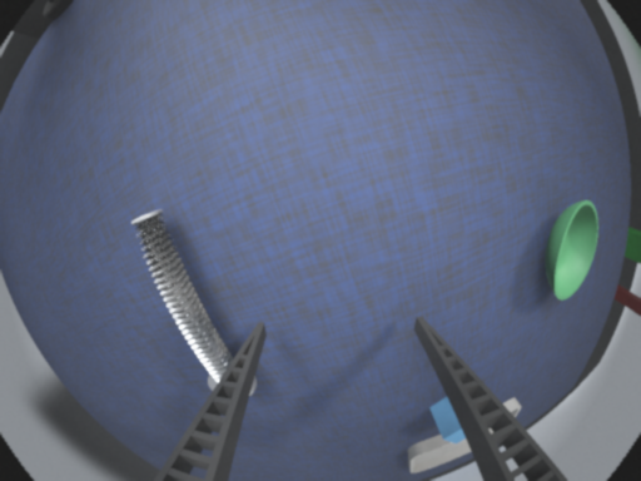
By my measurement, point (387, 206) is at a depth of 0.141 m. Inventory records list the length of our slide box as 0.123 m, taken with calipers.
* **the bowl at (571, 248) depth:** 0.147 m
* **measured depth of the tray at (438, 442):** 0.226 m
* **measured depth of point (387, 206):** 0.141 m
